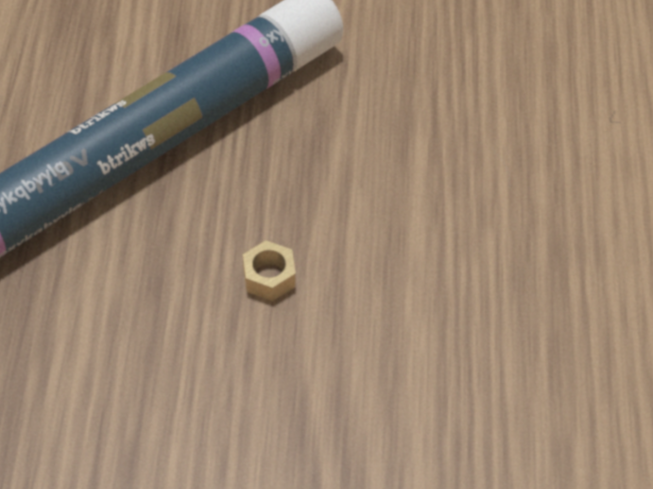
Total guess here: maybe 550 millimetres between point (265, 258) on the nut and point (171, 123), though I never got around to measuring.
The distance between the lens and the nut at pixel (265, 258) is 292 millimetres.
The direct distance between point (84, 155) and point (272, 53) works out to 47 millimetres.
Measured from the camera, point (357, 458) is 270 millimetres away.
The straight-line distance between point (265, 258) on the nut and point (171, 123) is 34 millimetres.
